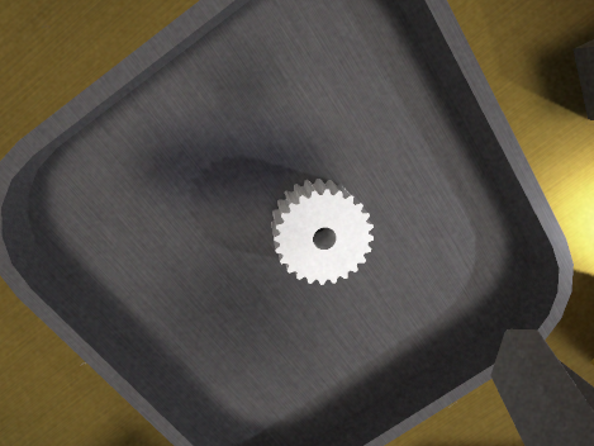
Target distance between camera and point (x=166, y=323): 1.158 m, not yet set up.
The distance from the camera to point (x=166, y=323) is 0.196 m.
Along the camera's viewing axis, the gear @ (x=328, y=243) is 0.176 m out.
